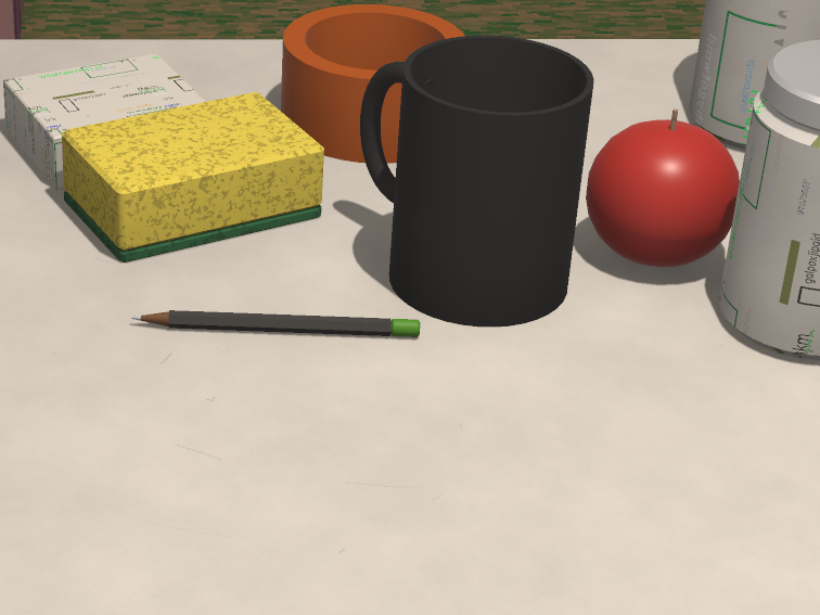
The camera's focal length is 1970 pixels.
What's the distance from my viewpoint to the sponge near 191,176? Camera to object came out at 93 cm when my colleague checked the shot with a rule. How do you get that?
Depth ~ 93.0 cm (from the question)
There's nothing to calculate: the depth is 93.0 cm.
